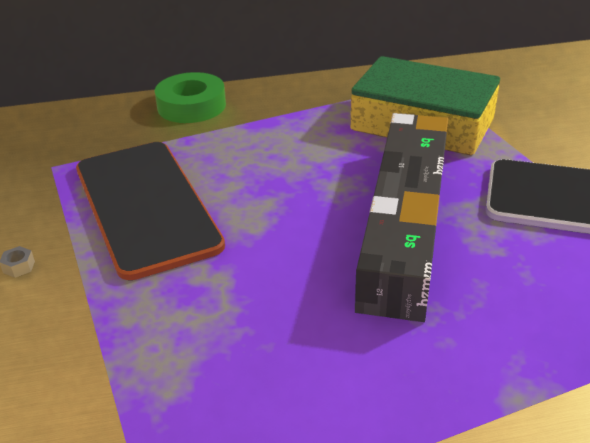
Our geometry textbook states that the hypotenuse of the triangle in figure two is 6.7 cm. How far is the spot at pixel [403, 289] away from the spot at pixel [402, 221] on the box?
roughly 5.4 cm
